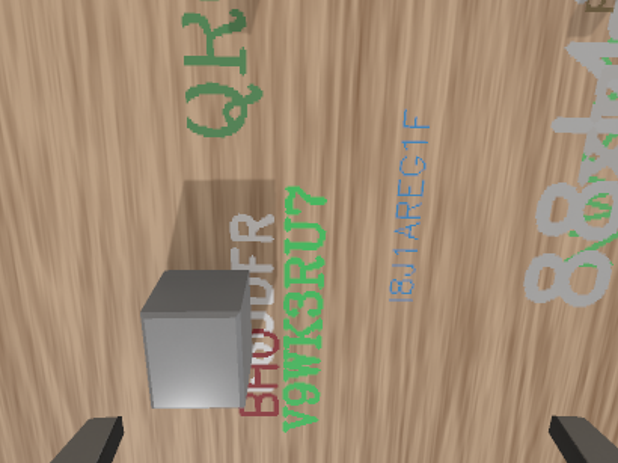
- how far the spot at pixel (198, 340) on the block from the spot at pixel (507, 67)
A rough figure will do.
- ~0.14 meters
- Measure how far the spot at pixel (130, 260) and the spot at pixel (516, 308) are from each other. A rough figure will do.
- ~0.15 meters
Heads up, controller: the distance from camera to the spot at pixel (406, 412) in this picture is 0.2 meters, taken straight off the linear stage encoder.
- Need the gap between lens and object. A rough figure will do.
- 0.2 meters
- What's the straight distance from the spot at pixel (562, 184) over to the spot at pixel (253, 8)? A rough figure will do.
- ~0.11 meters
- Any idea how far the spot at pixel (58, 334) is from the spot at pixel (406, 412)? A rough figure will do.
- ~0.13 meters
